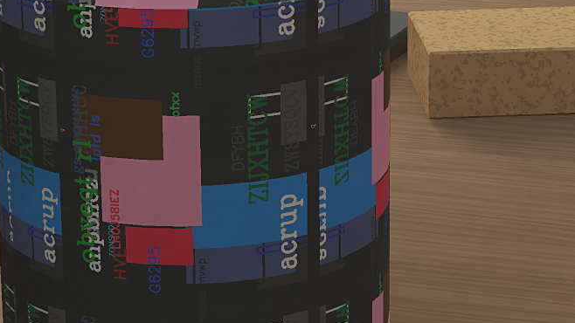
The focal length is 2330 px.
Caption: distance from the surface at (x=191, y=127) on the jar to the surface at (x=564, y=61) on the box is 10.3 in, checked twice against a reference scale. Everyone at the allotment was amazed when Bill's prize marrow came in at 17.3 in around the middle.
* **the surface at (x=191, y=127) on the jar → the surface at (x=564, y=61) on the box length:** 10.3 in
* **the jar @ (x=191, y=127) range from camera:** 18.8 in
